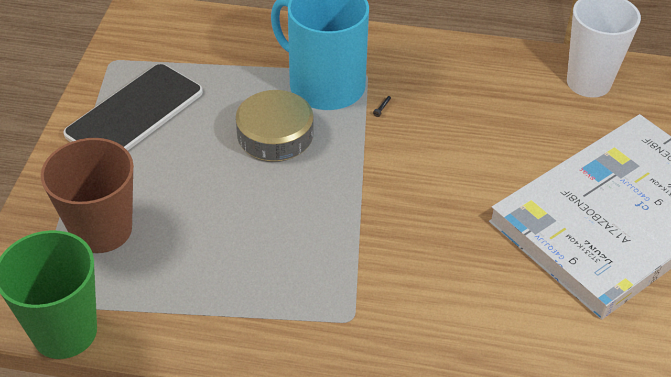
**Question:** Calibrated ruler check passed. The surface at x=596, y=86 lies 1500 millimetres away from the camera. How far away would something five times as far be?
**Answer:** 7500 millimetres

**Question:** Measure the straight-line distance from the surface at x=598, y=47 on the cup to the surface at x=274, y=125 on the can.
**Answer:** 470 millimetres

